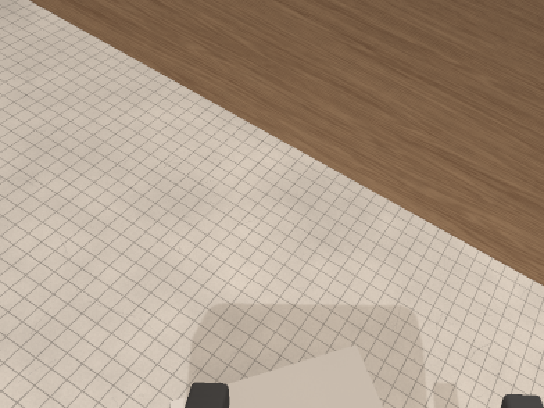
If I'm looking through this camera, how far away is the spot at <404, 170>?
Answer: It's 141.6 centimetres away.
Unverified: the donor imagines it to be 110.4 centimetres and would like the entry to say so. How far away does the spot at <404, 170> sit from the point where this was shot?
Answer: Close to 141.6 centimetres.
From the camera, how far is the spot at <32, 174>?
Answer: About 30.1 centimetres.
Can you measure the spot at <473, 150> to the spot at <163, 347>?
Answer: Around 139.2 centimetres.
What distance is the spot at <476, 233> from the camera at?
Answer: About 131 centimetres.
